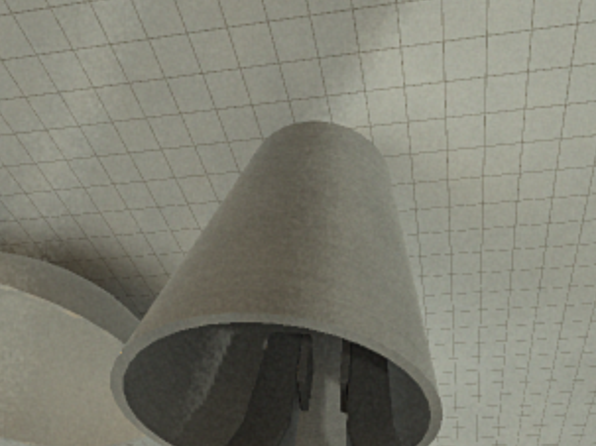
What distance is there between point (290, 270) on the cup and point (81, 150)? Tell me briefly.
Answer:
Roughly 5 in.
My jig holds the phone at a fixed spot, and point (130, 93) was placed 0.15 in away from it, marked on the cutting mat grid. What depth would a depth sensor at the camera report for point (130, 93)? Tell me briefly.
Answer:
0.15 in can't be right. It looks like about 7 in.
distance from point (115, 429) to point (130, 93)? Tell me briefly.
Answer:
It comes to 8 in.
